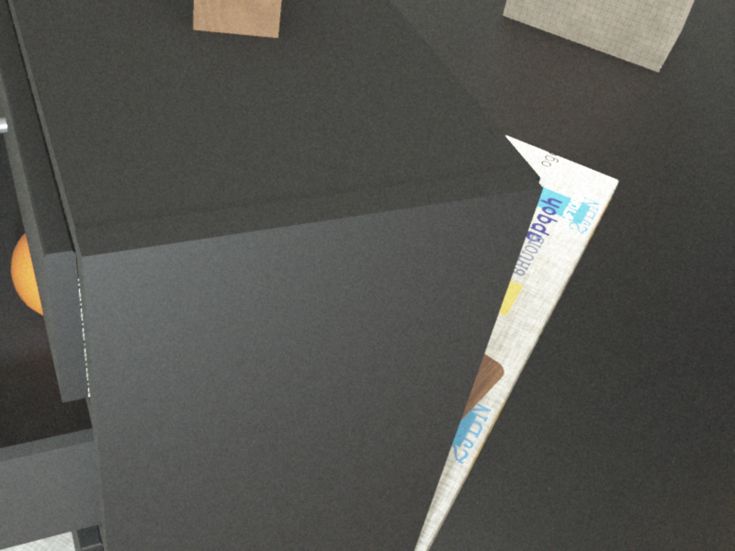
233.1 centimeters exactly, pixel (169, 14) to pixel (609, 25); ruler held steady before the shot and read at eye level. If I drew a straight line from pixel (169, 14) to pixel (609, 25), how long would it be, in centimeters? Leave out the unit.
233.1
